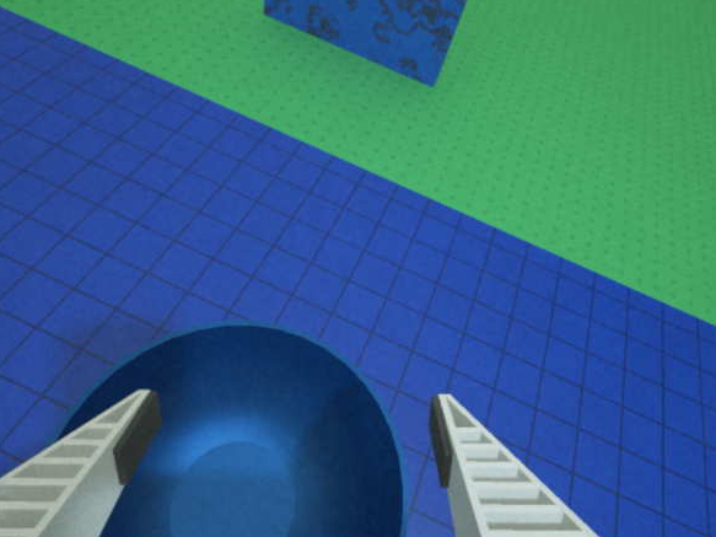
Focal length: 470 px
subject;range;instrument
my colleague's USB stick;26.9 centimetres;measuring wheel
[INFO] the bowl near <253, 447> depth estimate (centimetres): 27.2
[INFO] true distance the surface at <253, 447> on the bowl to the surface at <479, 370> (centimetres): 15.8
